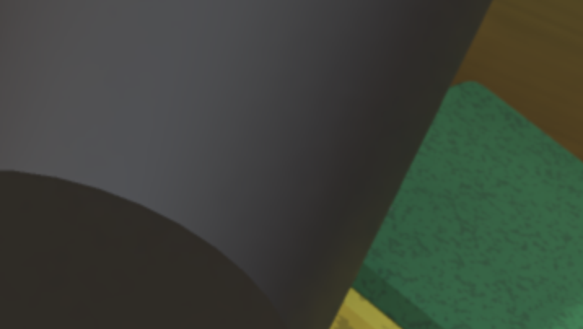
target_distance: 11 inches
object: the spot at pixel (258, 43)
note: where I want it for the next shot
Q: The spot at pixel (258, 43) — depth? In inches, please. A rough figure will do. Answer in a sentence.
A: The scene depth at the spot at pixel (258, 43) is 13 inches.
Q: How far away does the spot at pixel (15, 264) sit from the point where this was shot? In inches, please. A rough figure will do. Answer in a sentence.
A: Along the camera's viewing axis, the spot at pixel (15, 264) is 13 inches out.
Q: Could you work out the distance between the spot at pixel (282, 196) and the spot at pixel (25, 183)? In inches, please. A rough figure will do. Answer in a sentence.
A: A string stretched from the spot at pixel (282, 196) to the spot at pixel (25, 183) would measure 1 inch.
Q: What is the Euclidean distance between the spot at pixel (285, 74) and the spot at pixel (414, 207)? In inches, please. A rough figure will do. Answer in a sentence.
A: Going straight from the spot at pixel (285, 74) to the spot at pixel (414, 207) covers 3 inches.
